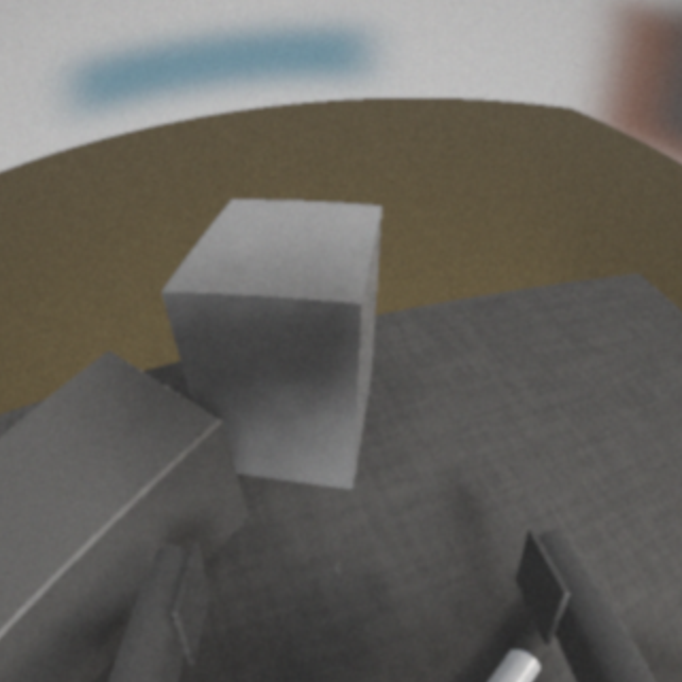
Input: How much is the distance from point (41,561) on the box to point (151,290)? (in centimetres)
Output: 180.9 centimetres
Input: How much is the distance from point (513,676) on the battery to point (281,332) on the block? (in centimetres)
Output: 11.2 centimetres
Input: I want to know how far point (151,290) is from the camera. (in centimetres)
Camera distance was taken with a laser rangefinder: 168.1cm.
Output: 168.1 centimetres
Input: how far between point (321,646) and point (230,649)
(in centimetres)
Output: 2.6 centimetres
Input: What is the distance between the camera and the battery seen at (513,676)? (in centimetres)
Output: 10 centimetres
